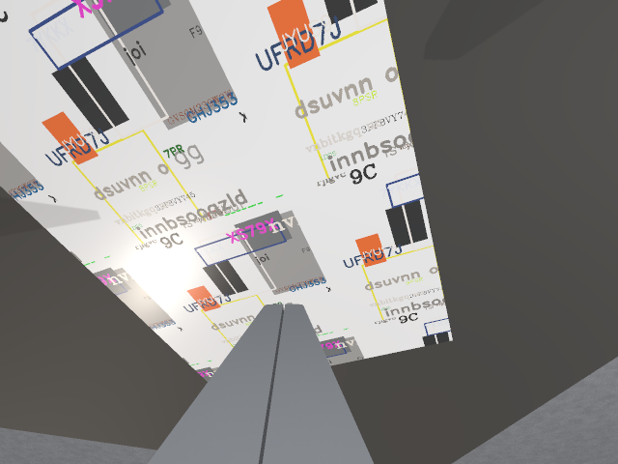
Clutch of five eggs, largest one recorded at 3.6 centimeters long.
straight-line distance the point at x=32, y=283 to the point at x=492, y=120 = 29.3 centimeters
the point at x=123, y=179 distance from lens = 15.9 centimeters
